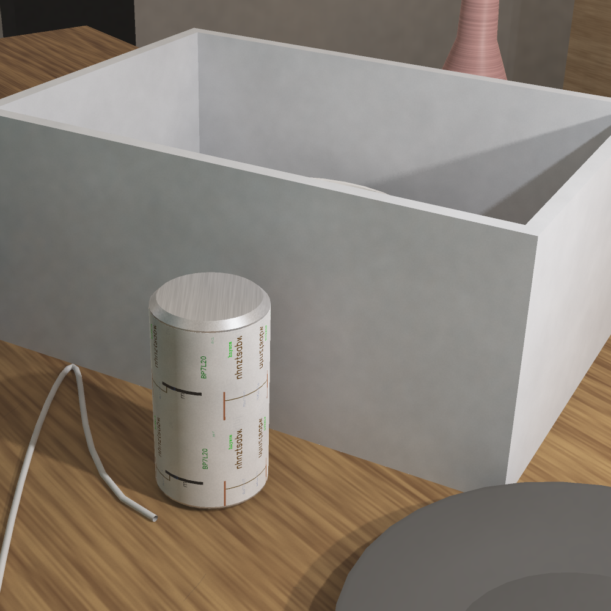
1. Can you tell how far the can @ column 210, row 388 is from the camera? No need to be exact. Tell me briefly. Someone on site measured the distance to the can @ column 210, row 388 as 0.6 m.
0.6 m, as you mentioned.
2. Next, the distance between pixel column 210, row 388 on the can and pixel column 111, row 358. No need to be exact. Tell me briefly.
0.18 m
